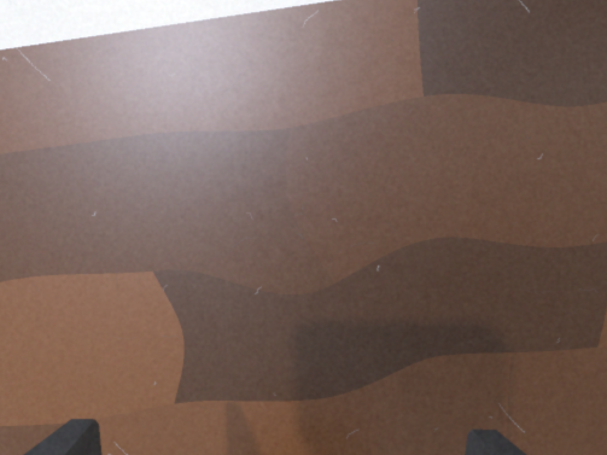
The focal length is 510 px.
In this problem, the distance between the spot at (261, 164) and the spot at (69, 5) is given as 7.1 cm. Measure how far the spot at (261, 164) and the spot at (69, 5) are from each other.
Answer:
7.1 cm
